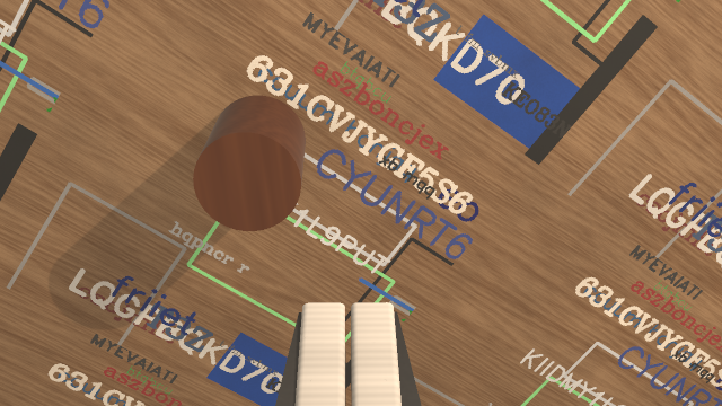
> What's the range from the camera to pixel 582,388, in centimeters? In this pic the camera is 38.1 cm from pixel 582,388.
38.1
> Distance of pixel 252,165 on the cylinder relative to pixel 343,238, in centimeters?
8.5
